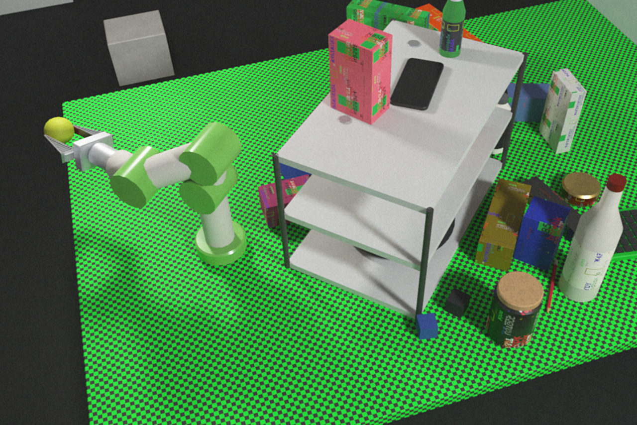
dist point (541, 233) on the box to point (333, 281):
1.4 feet
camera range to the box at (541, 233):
4.6 feet
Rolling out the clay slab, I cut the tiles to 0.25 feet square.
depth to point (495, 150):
5.6 feet
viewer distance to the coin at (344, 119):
4.4 feet
